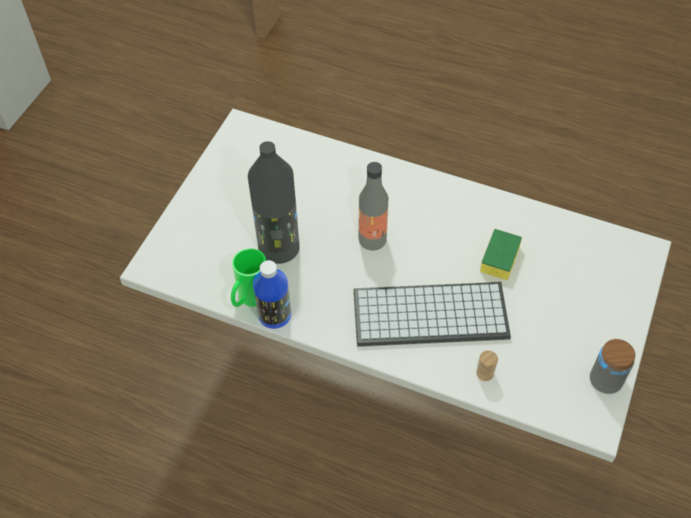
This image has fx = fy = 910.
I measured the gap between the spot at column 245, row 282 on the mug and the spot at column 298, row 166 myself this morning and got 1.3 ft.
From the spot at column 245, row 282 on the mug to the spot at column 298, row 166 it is 1.3 ft.
